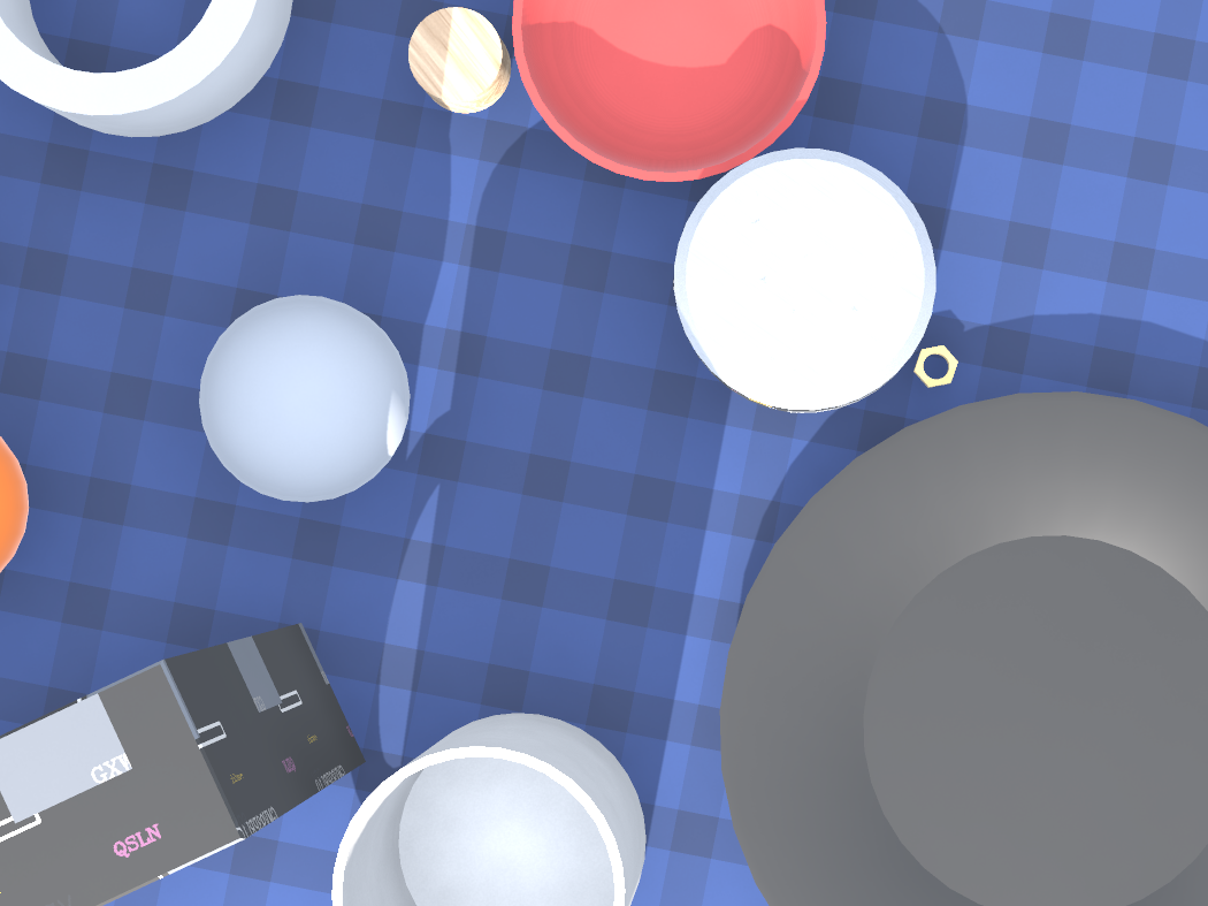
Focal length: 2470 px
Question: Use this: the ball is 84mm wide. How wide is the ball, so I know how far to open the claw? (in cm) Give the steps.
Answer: Real size ~ 8.4 cm, as given
No estimate is needed, so the answer is 8.4 cm.
